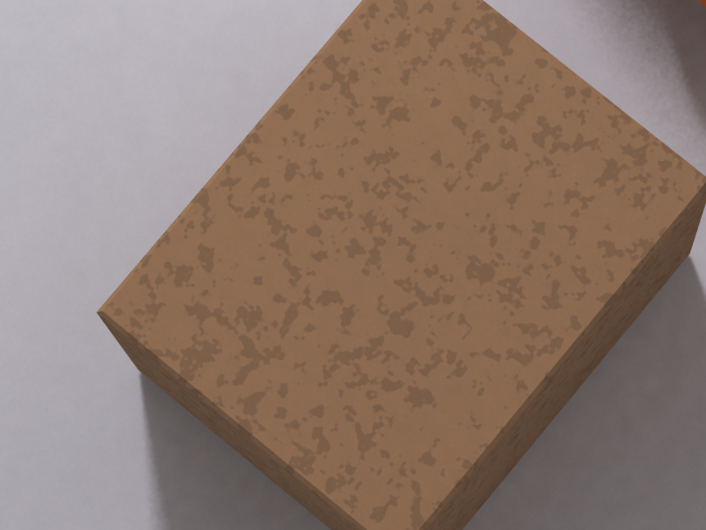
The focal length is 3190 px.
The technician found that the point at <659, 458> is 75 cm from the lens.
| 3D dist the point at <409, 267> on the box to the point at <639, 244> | 4.9 cm |
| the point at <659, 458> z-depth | 75 cm |
